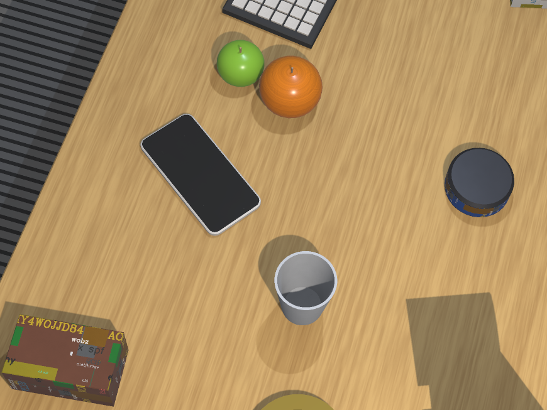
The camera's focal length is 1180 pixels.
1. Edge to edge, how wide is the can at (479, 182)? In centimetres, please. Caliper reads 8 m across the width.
That 8 m doesn't fit this picture. I'd estimate 8 centimetres.
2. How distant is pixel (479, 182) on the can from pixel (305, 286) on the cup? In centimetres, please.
25 centimetres.
